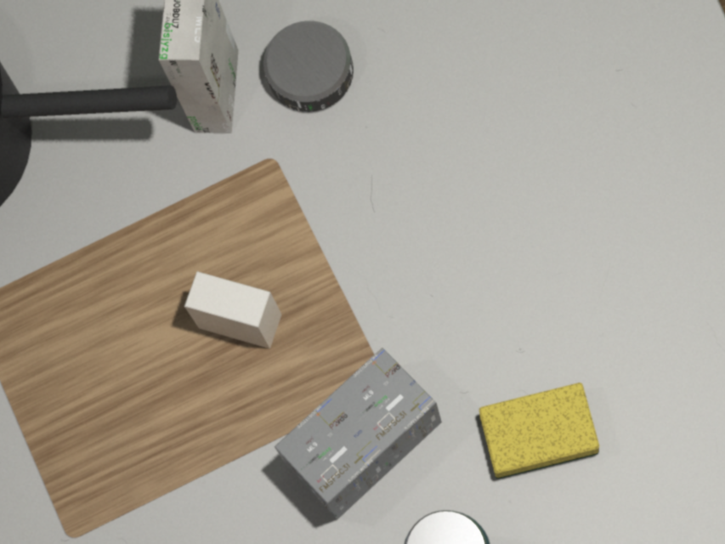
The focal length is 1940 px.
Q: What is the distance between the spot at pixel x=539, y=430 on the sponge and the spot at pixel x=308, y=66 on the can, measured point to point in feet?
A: 1.4 feet
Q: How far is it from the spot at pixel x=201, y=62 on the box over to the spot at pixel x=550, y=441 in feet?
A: 1.5 feet
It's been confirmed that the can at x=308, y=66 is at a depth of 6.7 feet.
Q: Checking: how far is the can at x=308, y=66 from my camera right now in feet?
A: 6.7 feet
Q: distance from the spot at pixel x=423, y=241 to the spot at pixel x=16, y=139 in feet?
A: 1.4 feet
